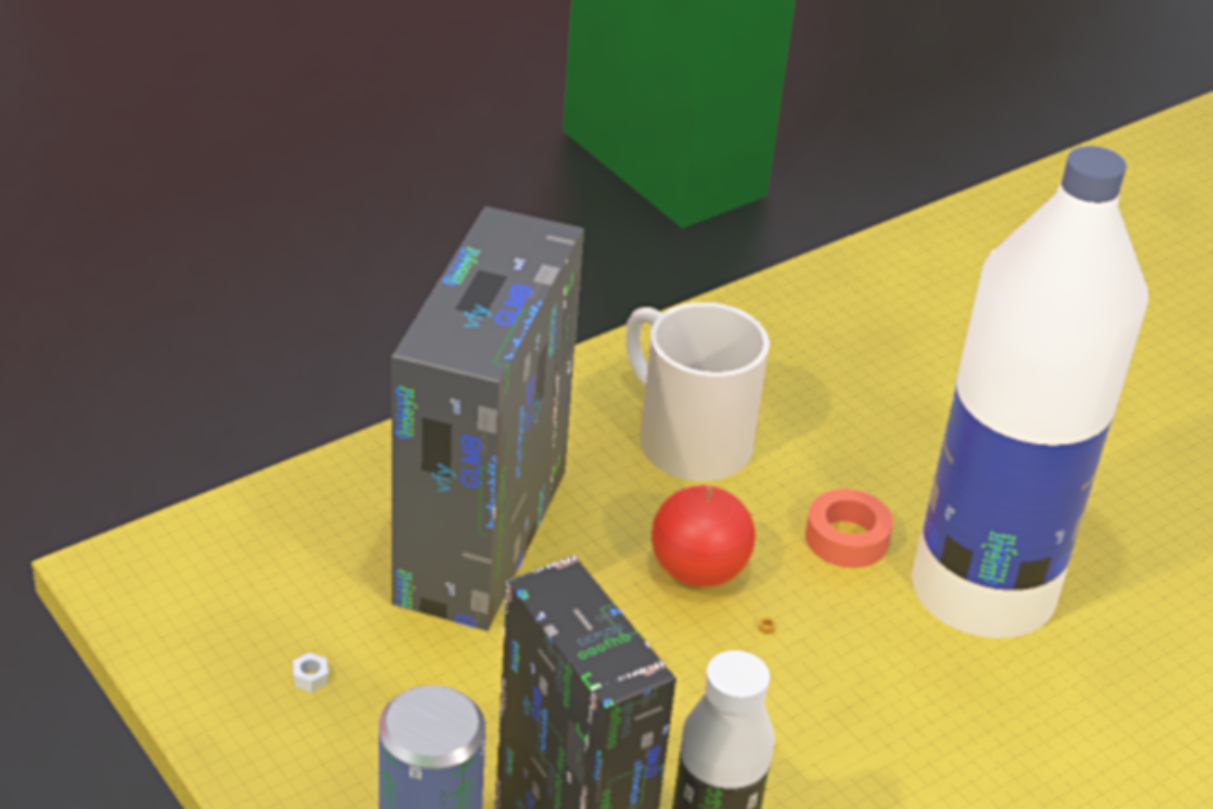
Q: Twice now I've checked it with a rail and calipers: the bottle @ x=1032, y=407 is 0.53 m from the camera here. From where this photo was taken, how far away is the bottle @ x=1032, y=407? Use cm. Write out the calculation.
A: Distance from the camera ≈ 53.0 cm (as stated)
No estimate is needed, so the answer is 53.0 cm.
